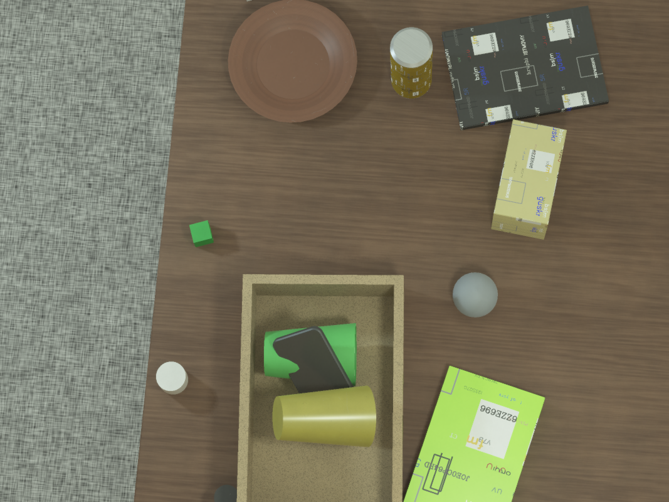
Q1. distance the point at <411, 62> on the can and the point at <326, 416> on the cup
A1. ~0.45 m

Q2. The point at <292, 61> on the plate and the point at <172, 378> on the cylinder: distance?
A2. ~0.45 m

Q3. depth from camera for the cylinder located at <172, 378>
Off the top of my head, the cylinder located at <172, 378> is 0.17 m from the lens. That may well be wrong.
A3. ~2.43 m

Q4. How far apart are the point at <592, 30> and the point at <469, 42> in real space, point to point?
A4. ~0.16 m

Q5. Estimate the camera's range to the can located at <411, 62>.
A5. ~2.4 m

